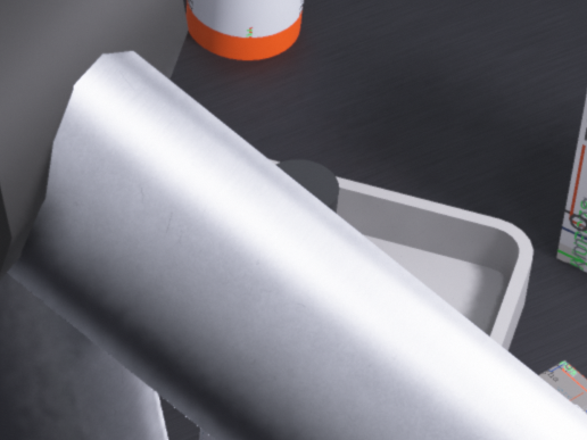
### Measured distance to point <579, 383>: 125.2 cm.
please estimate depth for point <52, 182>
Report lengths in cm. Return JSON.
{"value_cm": 72.8}

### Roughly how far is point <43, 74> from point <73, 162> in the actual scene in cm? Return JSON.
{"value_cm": 1.9}

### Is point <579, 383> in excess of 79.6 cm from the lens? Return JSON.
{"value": true}

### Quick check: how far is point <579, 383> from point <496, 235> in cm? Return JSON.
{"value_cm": 12.1}

